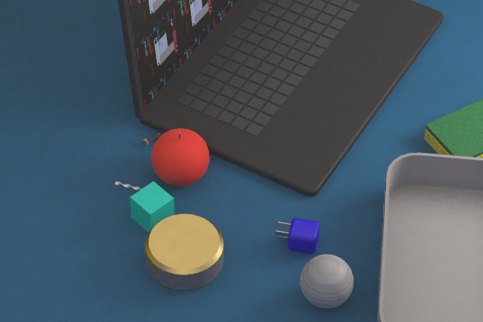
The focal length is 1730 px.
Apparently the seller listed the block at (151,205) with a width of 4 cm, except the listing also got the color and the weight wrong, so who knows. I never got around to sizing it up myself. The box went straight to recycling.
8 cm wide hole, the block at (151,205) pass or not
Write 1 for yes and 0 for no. 1
